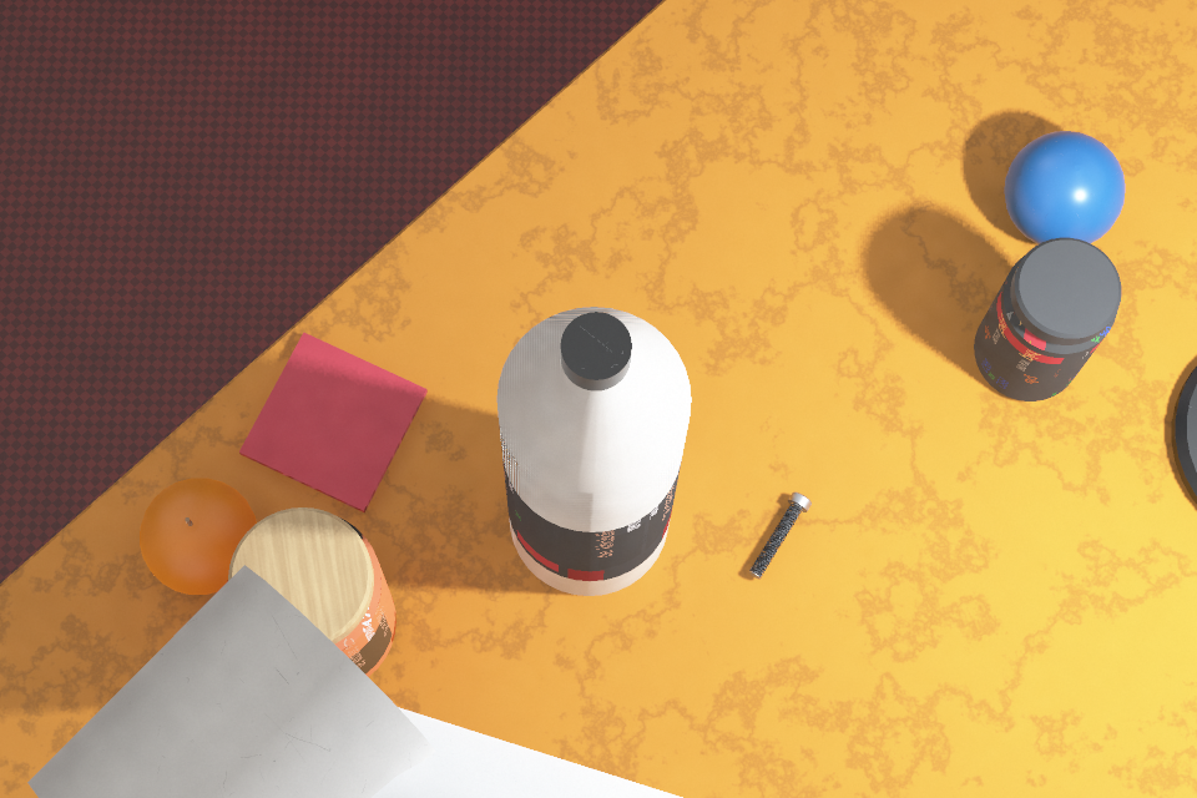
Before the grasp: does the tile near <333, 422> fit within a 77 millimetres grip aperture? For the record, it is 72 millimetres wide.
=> yes
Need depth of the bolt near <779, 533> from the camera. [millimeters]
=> The camera is 1134 millimetres from the bolt near <779, 533>.
